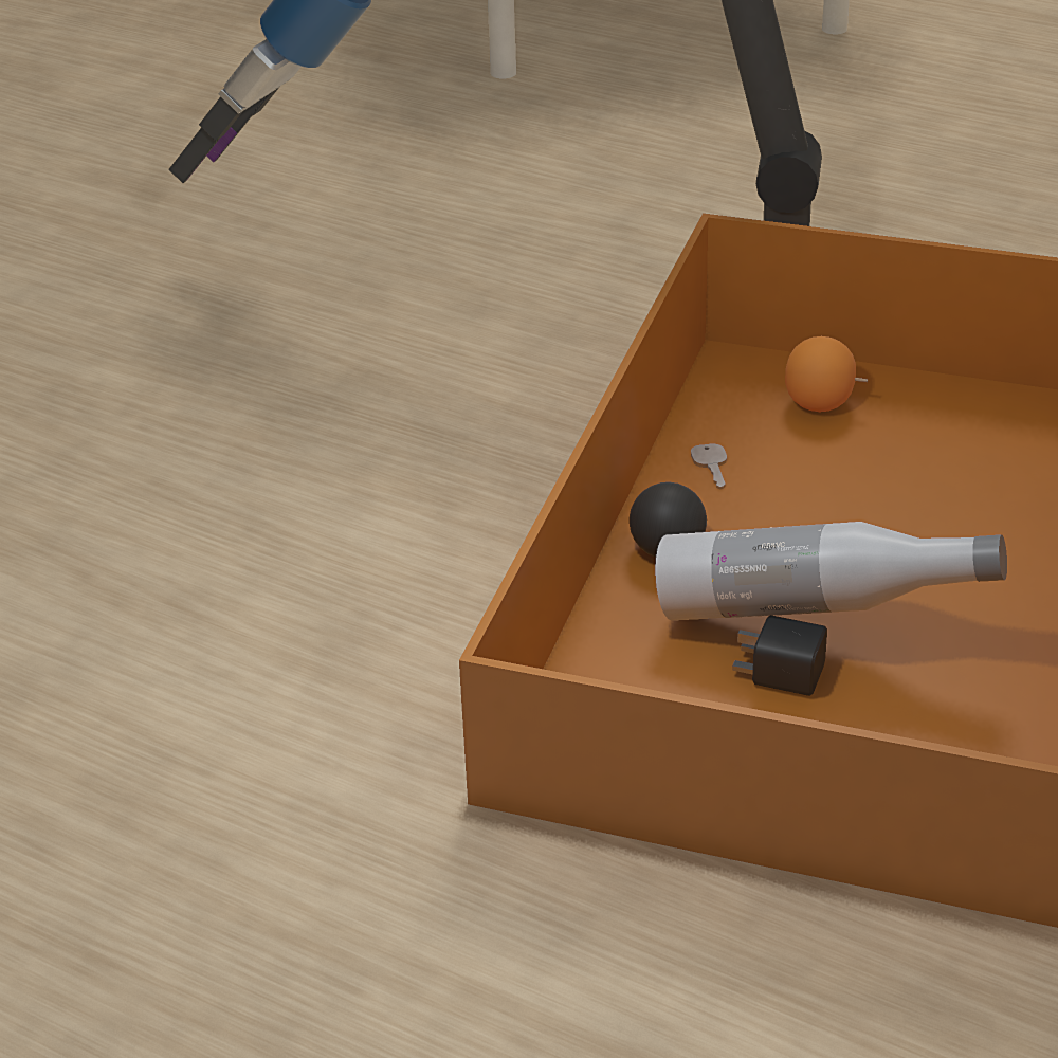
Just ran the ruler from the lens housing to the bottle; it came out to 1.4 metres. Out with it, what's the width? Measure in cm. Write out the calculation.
Depth = 140.0 cm (from the question)
Edge pixels: (828, 524), (834, 611)
Apparent size = sqrt((834 - 828)**2 + (611 - 524)**2) = 87 px
Focal length ~ 2090 px
True size = depth * apparent size / focal length = 140.0 * 87 / 2090 = 5.8 cm
